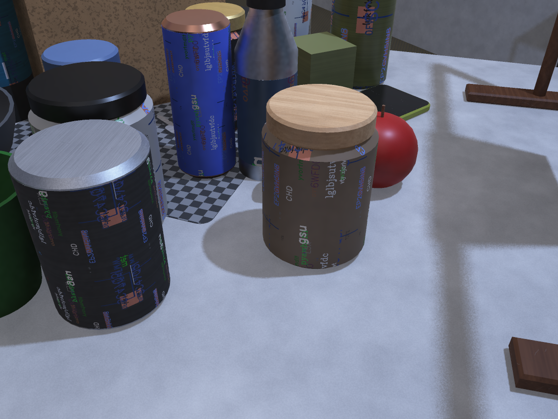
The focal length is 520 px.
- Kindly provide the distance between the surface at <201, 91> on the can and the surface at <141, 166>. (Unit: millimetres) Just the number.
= 151
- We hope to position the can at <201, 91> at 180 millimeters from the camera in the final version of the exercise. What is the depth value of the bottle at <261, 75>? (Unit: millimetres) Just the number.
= 402
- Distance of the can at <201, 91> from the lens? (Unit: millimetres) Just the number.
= 409
